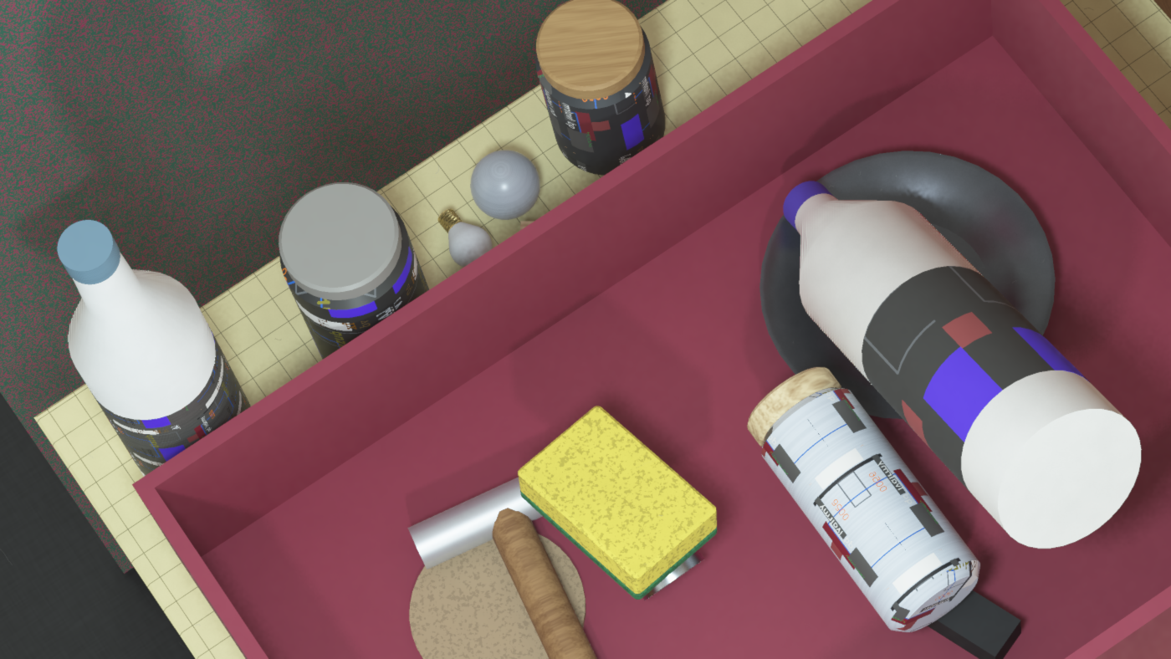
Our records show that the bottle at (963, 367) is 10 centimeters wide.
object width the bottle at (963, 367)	10 centimeters
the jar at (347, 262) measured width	9 centimeters
